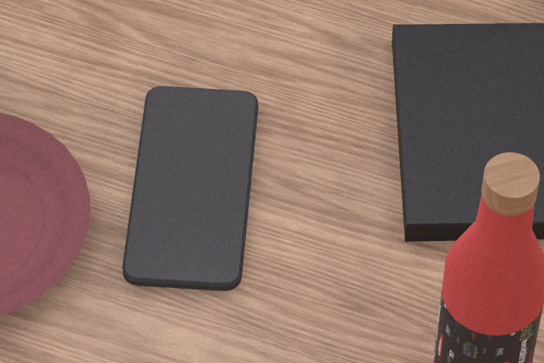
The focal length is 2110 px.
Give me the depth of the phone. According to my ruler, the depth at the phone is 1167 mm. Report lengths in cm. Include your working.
Depth ≈ 116.7 cm (given)
There's nothing to calculate: the depth is 116.7 cm.
